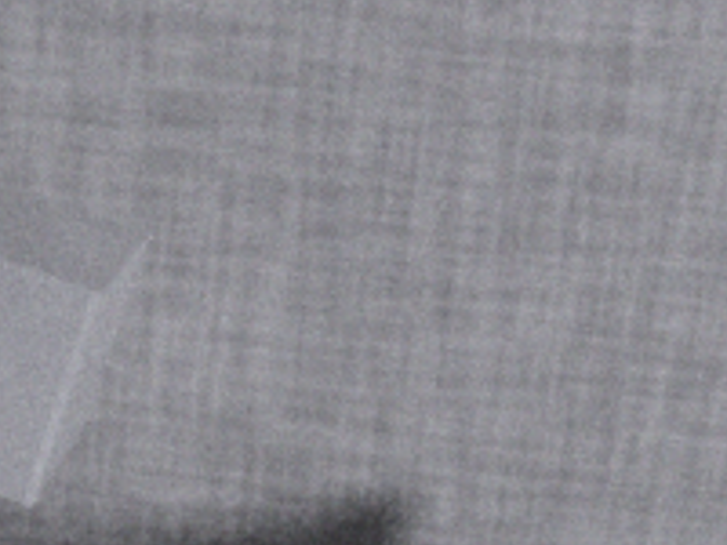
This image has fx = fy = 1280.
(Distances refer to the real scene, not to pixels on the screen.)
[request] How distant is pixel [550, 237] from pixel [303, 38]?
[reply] Approximately 1.7 inches.
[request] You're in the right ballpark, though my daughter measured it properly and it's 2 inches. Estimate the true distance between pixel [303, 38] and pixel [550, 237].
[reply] 2 inches.
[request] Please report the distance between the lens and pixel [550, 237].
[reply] Approximately 8.1 inches.
